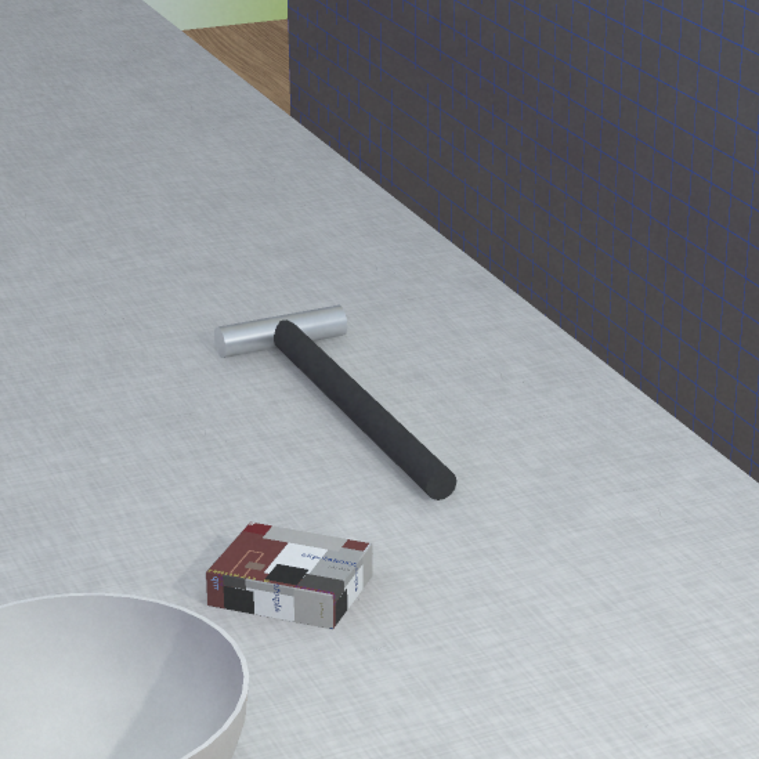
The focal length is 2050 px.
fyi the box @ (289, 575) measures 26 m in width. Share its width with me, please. 26 m can't be right. It looks like about 0.1 m.
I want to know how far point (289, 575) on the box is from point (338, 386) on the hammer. Approx. 0.3 m.
